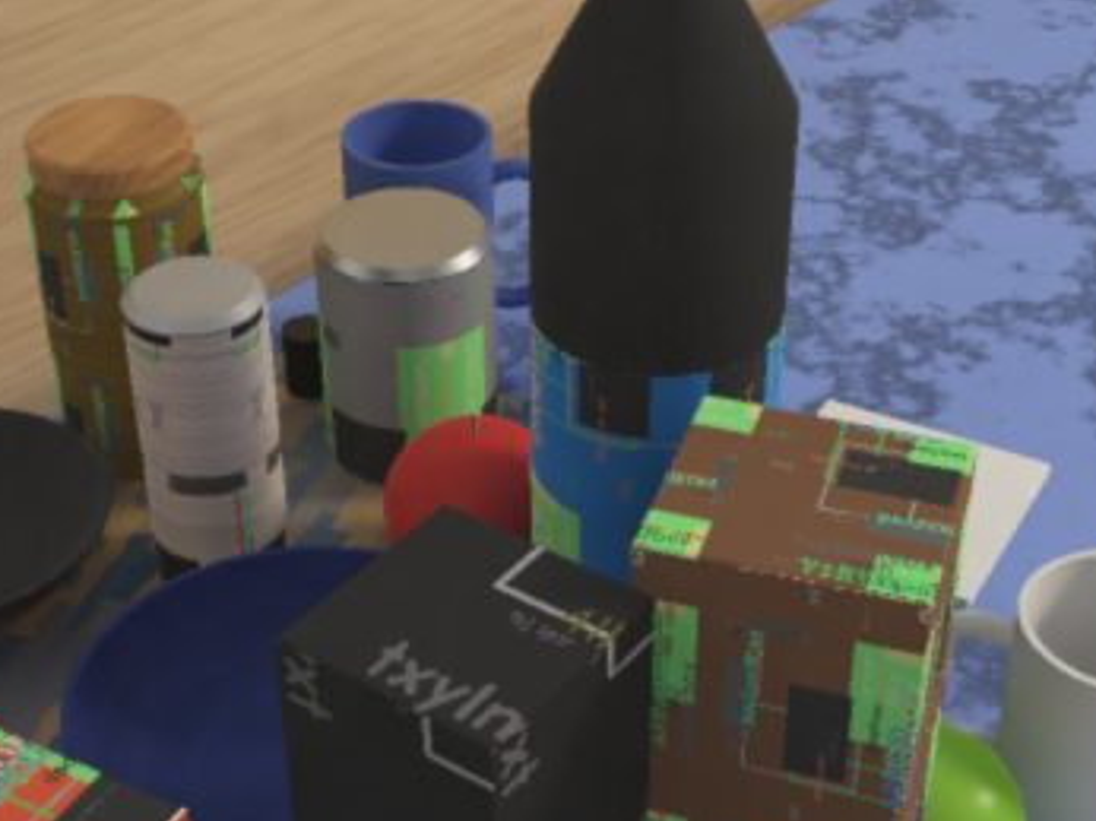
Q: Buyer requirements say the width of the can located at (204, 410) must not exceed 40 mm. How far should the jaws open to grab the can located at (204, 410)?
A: Close to 49 mm.
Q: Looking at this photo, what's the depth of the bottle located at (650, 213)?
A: 662 mm.
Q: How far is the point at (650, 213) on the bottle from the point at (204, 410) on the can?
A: The distance is about 209 mm.
